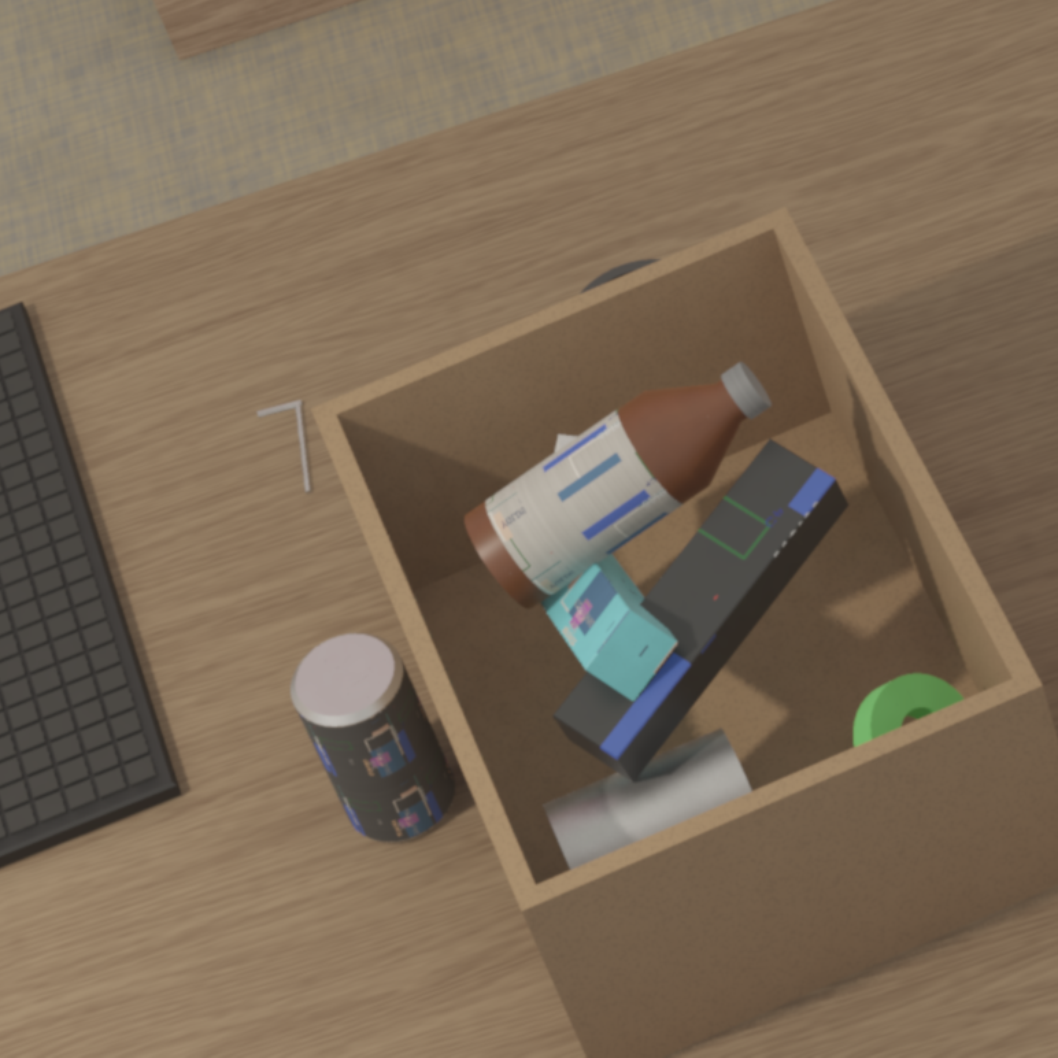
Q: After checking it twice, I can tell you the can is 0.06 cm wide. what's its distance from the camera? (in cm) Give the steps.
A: 0.06 cm can't be right, so I'll go by the picture.
True size ~ 6.4 cm
Edge pixels: (322, 762), (425, 713)
Size in the image = sqrt((425 - 322)**2 + (762 - 713)**2) = 114 px
Focal length ~ 4930 px
Depth = focal length * true size / size in the image = 4930 * 6.4 / 114 = 276.8 cm
